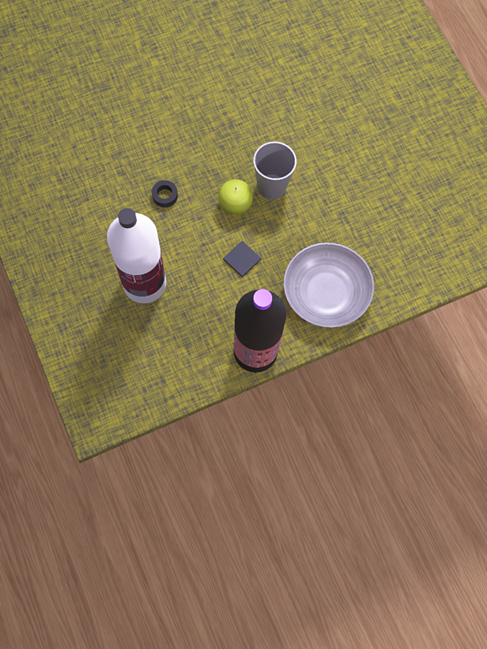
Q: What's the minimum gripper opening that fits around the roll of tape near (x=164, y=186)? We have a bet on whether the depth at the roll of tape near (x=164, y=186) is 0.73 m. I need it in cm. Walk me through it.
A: Depth ≈ 166.5 cm
Edges: (152, 196), (177, 191)
Apparent size = √((177 - 152)² + (196 - 191)²) = 25 px
Focal length ≈ 800 px
True size = depth · apparent size / focal length = 166.5 · 25 / 800 = 5.2 cm
